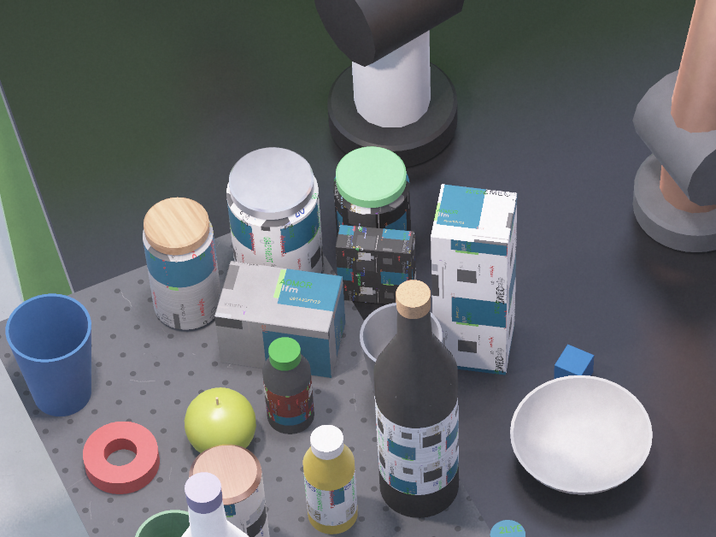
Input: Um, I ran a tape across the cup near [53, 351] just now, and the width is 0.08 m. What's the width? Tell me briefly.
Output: Based on your figure, 0.08 m.
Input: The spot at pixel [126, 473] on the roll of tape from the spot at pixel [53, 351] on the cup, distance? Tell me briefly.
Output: It comes to 0.17 m.
